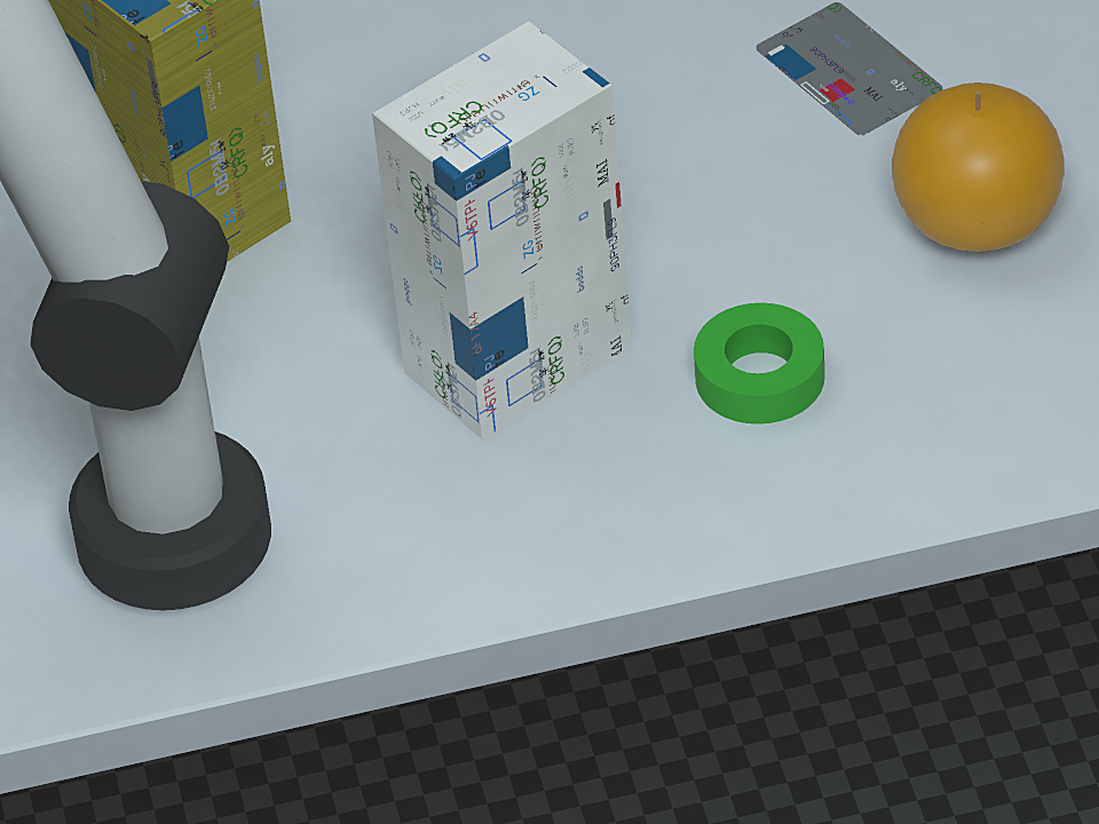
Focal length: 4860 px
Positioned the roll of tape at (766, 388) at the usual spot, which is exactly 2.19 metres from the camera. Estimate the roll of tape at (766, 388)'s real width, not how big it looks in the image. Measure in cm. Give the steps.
Distance from the camera ≈ 219.0 cm (from the question)
Opposite edges: (695, 366), (823, 360)
Apparent span = sqrt((823 - 695)^2 + (366 - 360)^2) = 128 px
True span = distance from the camera * apparent span / focal length = 219.0 * 128 / 4860 = 5.8 cm
